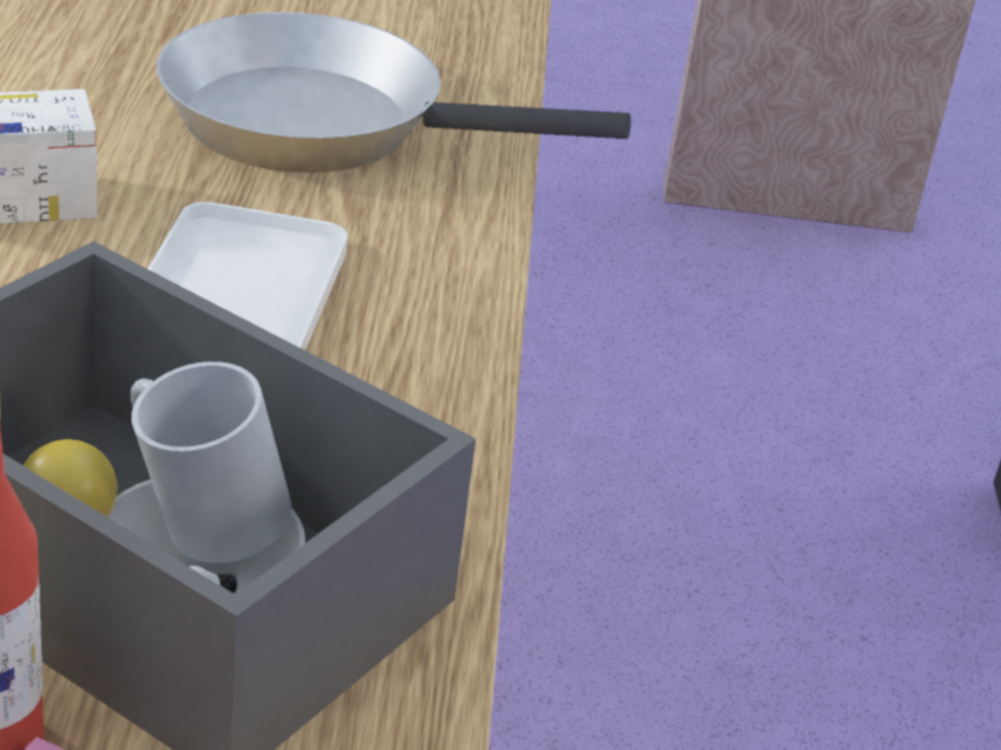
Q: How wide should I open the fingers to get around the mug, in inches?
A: 2.8 inches
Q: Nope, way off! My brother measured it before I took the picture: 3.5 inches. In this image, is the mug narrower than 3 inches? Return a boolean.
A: false
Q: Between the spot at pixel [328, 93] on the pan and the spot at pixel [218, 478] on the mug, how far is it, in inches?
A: 33 inches
